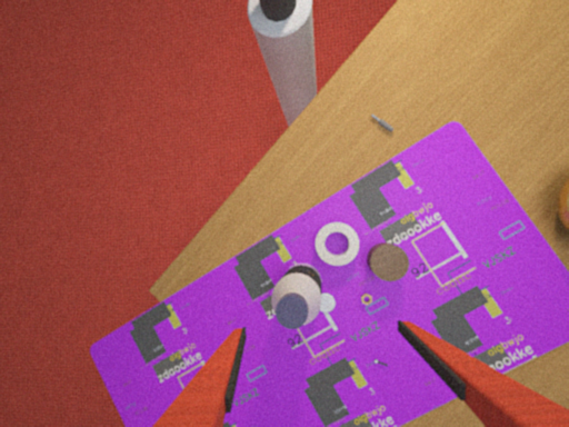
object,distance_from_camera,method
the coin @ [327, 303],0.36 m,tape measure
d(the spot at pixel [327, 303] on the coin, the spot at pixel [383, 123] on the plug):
0.25 m.
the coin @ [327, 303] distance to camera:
0.36 m.
